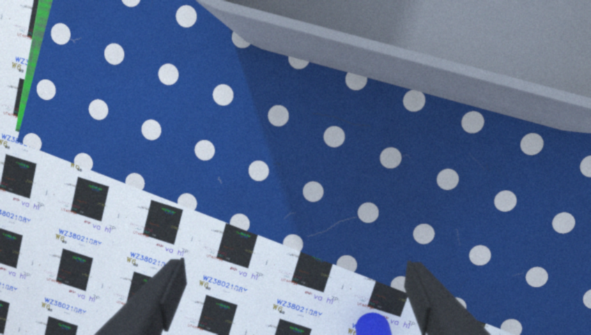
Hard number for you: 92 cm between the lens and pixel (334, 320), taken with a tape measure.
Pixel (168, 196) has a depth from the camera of 17 cm.
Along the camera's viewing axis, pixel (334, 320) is 92 cm out.
